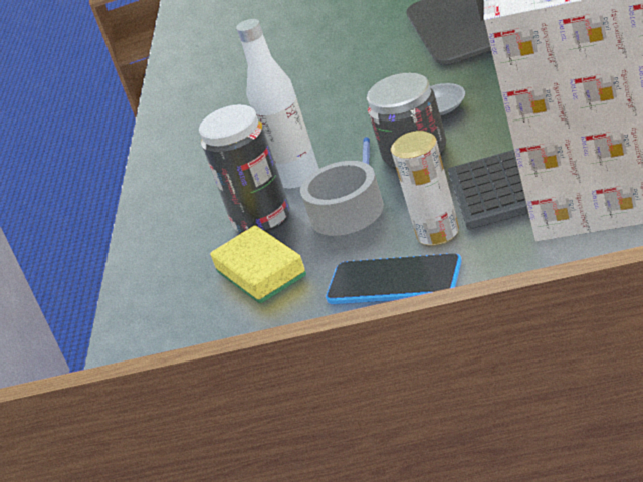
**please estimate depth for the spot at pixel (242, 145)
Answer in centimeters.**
Approximately 173 centimeters.

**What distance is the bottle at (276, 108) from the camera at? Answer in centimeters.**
Approximately 181 centimeters.

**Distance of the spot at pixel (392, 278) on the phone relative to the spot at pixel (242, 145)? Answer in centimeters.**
Approximately 26 centimeters.

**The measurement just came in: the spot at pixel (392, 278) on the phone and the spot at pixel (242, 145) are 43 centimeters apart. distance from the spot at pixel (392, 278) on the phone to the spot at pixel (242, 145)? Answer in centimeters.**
43 centimeters.

